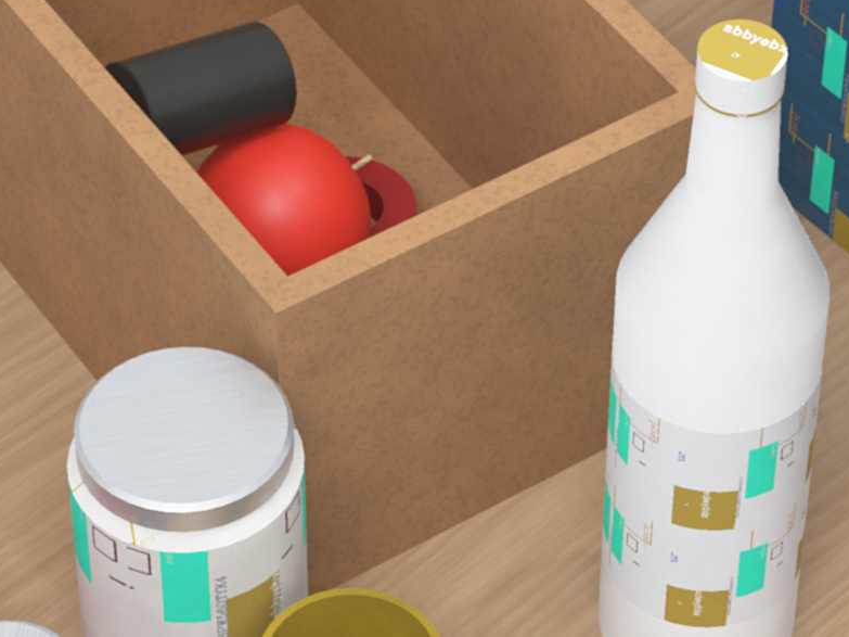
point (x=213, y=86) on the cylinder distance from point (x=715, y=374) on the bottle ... 0.27 meters
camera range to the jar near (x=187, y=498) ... 1.42 meters
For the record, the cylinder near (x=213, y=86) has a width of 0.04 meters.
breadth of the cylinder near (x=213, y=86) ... 0.04 meters
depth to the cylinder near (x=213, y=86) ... 1.51 meters
